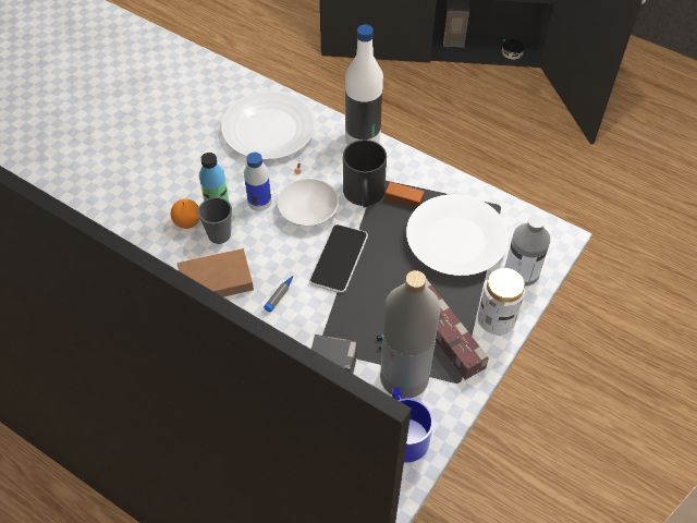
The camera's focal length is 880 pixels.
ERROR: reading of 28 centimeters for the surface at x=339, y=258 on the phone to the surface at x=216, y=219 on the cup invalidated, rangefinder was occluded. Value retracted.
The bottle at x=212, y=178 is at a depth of 169 centimeters.
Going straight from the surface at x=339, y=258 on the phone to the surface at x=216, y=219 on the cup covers 26 centimeters.
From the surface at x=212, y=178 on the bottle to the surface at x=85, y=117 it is 44 centimeters.
